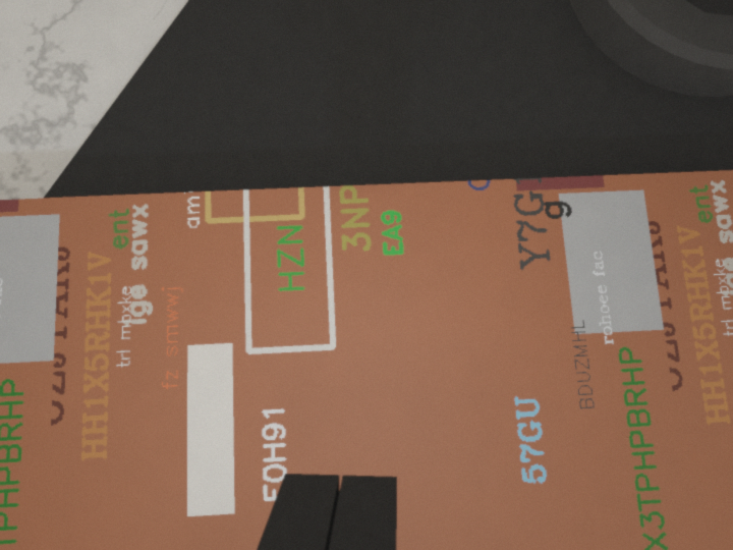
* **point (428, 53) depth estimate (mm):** 208
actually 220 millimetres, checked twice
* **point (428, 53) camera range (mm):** 220
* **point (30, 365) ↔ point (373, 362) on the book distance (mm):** 99
